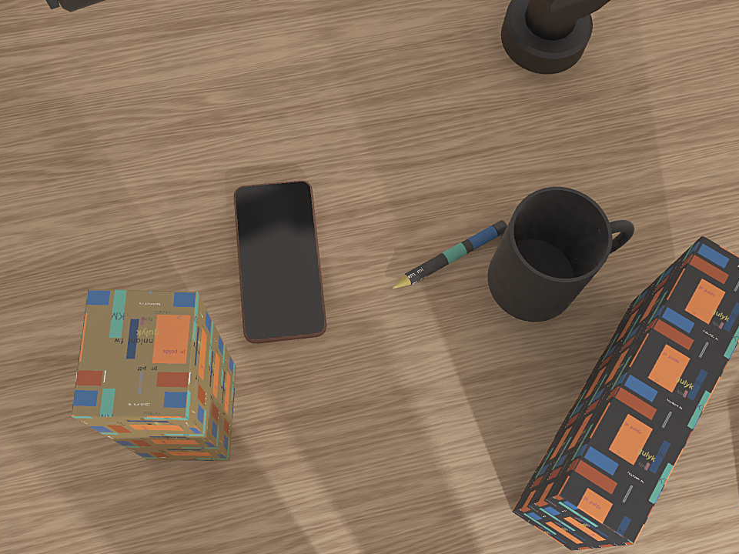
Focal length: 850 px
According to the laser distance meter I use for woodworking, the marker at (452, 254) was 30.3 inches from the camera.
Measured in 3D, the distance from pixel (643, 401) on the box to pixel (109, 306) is 14.1 inches.
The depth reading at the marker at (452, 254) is 30.3 inches.
